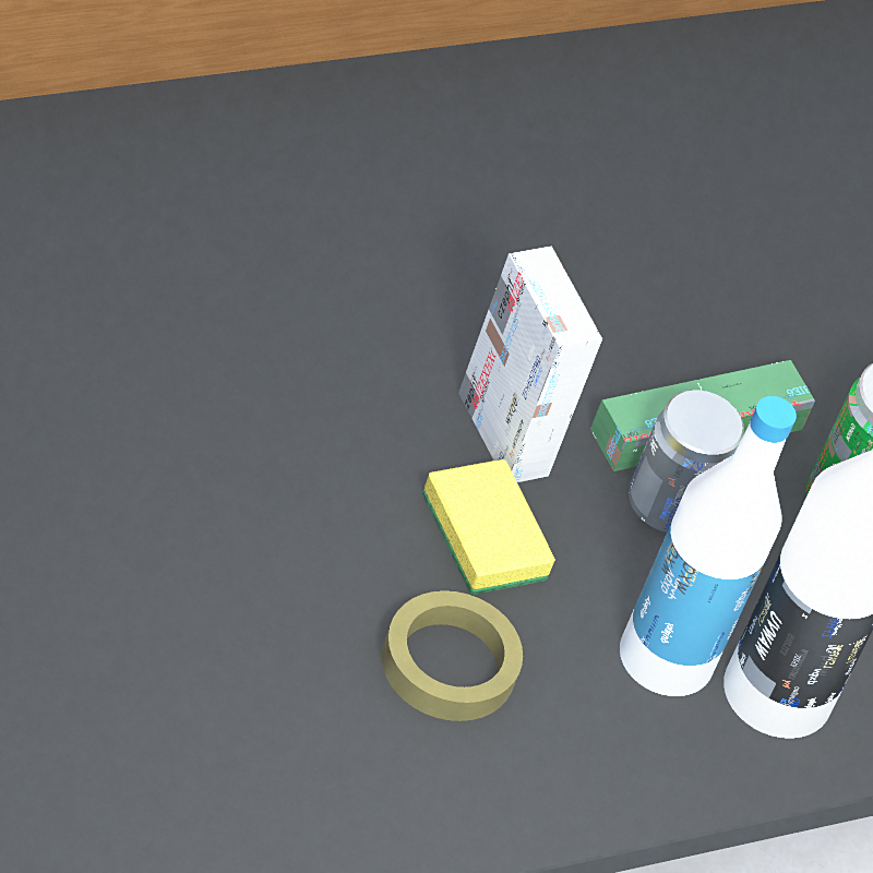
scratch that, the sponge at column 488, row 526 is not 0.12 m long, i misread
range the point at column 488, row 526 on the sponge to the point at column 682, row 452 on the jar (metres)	0.16
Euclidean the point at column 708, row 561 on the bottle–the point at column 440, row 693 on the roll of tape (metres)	0.23
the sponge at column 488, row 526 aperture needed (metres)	0.07
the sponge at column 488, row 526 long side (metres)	0.11
